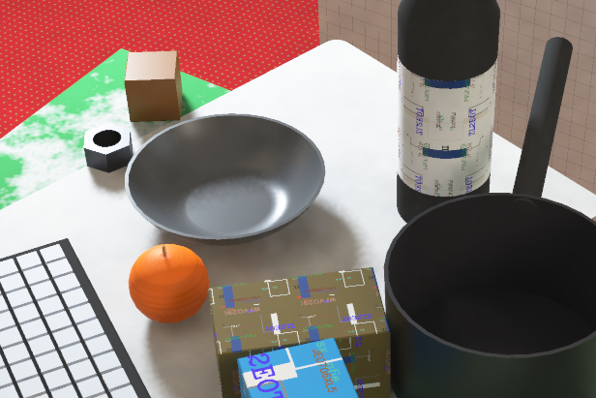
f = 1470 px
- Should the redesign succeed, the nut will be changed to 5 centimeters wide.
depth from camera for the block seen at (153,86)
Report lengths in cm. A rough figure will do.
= 128
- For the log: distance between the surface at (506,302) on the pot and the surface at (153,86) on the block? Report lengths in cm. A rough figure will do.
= 38
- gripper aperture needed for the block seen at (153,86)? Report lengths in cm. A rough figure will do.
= 5
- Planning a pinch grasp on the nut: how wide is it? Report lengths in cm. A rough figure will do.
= 4
